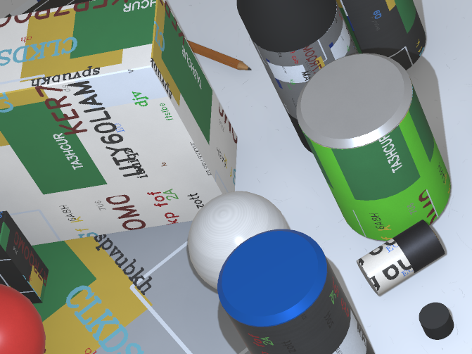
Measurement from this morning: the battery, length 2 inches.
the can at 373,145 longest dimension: 4.5 inches
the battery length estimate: 2 inches
